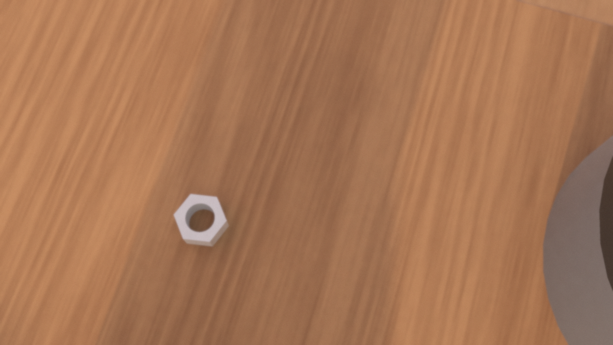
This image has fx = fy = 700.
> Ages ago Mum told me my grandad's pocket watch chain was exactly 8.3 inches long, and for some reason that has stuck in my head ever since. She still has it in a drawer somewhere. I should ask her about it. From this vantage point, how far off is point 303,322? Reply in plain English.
Roughly 7.6 inches.
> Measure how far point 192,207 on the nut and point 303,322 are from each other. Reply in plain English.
1.7 inches or so.
